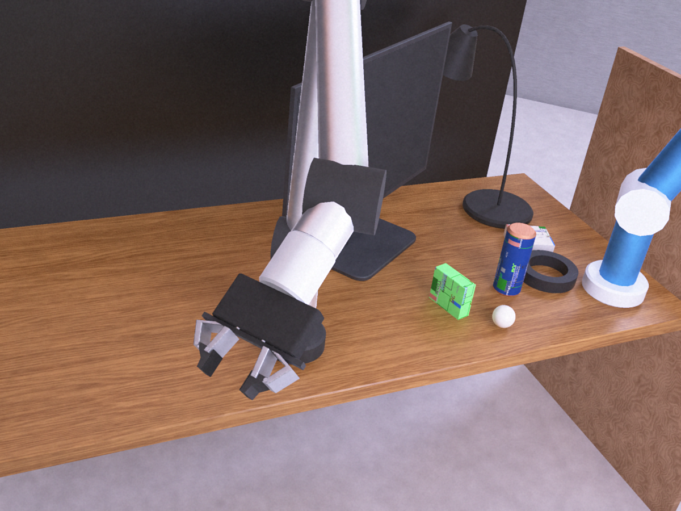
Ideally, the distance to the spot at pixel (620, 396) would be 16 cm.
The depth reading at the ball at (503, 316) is 135 cm.
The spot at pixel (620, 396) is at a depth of 197 cm.
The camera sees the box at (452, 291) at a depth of 137 cm.
